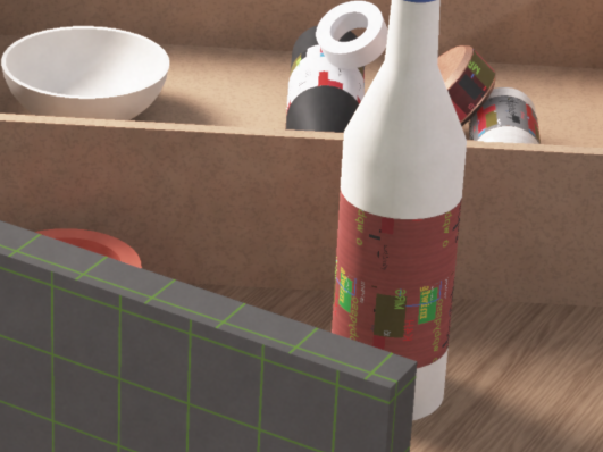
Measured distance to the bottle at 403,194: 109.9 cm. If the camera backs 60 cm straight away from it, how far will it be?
169.9 cm
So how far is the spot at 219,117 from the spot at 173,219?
20.5 cm
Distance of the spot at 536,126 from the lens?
138.6 cm
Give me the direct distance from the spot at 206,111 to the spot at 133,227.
21.2 cm
